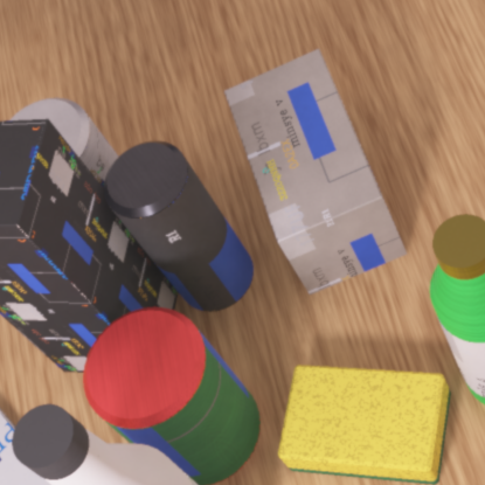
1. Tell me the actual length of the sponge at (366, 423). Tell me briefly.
Along its longest axis, the sponge at (366, 423) measures 9.5 cm.
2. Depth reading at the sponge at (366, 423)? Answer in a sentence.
The range from the camera to the sponge at (366, 423) is 72.4 cm.
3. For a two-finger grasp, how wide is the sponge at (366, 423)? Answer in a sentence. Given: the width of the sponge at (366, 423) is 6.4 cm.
The physical width of the sponge at (366, 423) comes out to 6.4 cm.
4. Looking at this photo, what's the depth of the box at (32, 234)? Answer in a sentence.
Seen from the camera, the box at (32, 234) lies at a depth of 66.2 cm.
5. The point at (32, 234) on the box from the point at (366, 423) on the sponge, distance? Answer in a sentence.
Going straight from the point at (32, 234) on the box to the point at (366, 423) on the sponge covers 22.4 cm.
